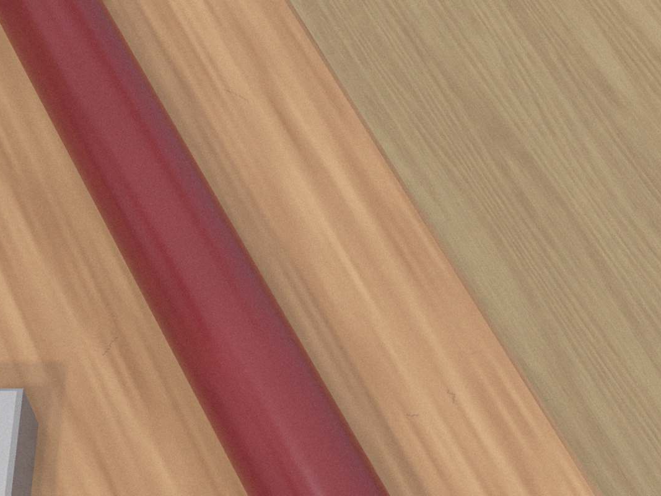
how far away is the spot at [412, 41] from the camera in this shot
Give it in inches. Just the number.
55

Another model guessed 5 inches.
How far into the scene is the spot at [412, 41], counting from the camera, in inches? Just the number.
55

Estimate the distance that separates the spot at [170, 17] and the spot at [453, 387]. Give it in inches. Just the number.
5

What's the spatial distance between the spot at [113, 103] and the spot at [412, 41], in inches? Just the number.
44

